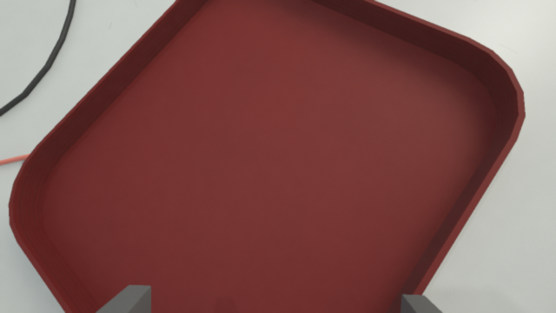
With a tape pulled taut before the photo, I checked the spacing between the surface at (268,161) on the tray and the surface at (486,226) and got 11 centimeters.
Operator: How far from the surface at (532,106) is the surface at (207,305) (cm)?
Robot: 19.4 centimeters
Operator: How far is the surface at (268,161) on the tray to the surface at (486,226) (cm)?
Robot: 11 centimeters
